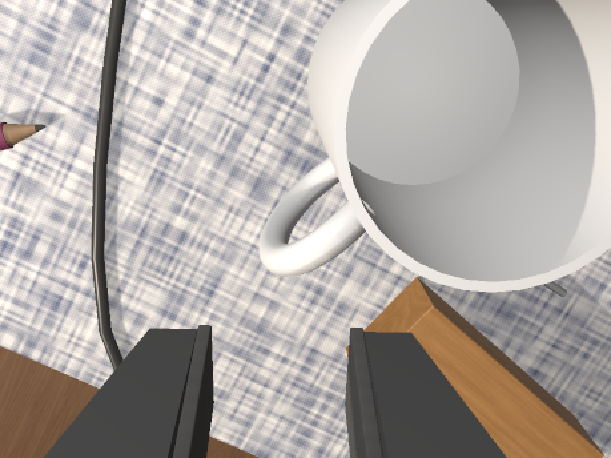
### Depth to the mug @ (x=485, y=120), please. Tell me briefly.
The z-distance from the camera to the mug @ (x=485, y=120) is 12 inches.

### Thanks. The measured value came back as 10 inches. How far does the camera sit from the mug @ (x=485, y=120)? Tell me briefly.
The camera sees the mug @ (x=485, y=120) at a depth of 10 inches.

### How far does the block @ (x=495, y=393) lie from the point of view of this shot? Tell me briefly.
The range from the camera to the block @ (x=495, y=393) is 10 inches.

